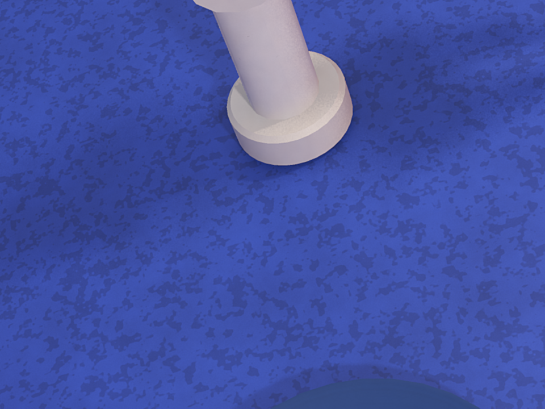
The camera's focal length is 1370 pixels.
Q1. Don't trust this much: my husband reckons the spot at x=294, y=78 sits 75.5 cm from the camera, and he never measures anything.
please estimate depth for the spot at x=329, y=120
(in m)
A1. 1.036

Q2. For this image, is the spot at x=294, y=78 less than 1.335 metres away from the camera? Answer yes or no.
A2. Yes

